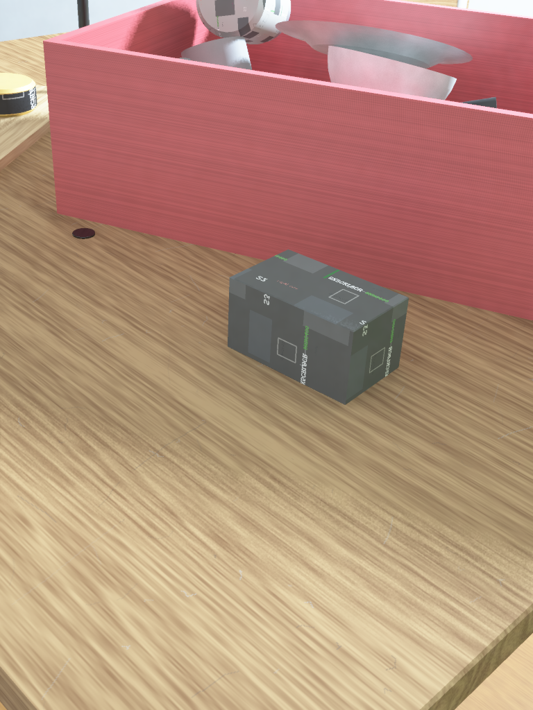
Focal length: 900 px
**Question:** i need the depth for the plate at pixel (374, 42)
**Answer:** 89.6 cm

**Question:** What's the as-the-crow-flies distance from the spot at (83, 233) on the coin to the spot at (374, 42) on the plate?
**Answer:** 34.4 cm

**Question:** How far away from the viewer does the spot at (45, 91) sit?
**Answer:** 123.2 cm

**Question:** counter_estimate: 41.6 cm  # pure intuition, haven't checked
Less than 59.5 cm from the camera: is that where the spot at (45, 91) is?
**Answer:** no

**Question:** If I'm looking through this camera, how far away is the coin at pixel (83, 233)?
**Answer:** 87.3 cm

